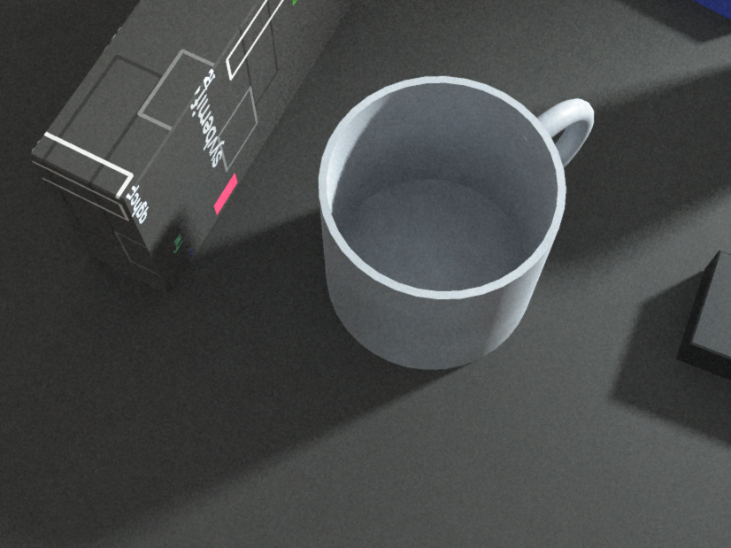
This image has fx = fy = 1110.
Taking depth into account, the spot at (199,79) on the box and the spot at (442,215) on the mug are 0.136m apart.
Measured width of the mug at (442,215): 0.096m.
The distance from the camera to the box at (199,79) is 0.448m.
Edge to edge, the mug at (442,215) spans 0.096m.
